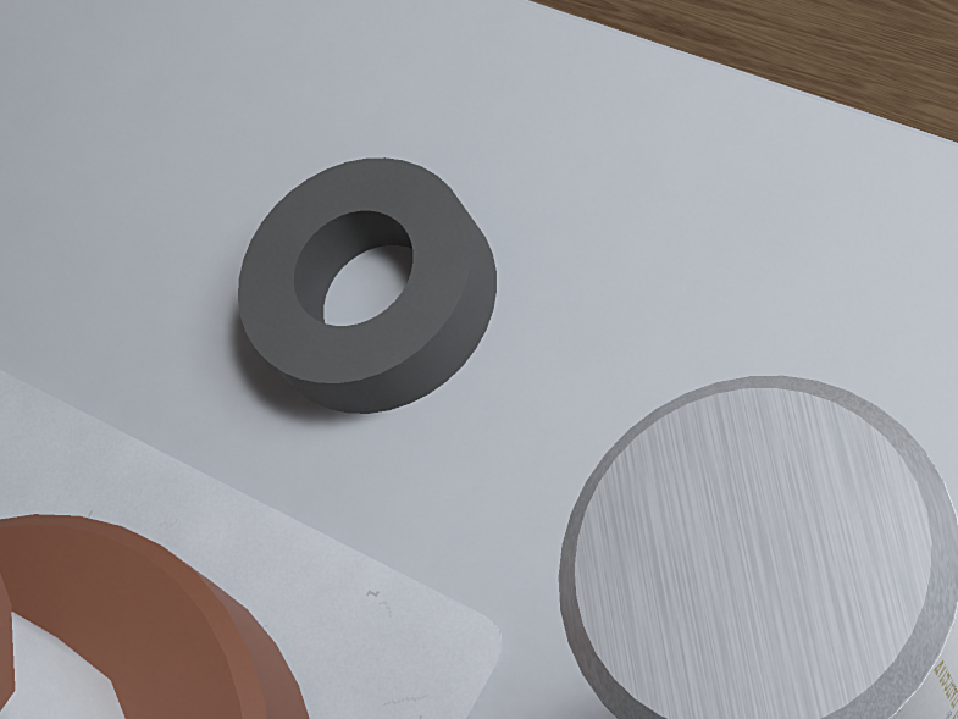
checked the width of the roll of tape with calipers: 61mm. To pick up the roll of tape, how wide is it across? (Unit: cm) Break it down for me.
Physical size = 6.1 cm, as given
So the width is 6.1 cm.
